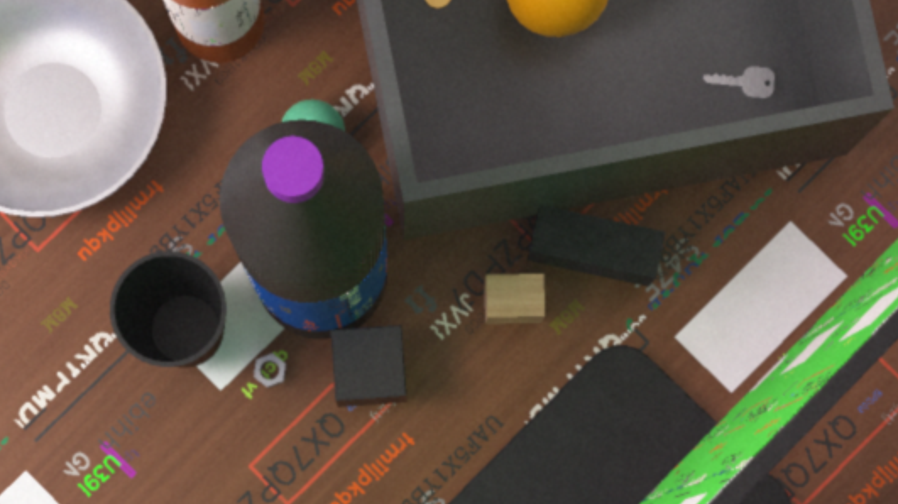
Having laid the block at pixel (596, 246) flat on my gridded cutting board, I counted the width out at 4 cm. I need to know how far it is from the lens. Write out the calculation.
True size ~ 4.0 cm (your figure)
Edge pixels: (590, 272), (601, 219)
Apparent size = sqrt((601 - 590)**2 + (272 - 219)**2) = 54 px
Focal length ~ 1820 px
Distance = focal length * true size / apparent size = 1820 * 4.0 / 54 = 134.8 cm
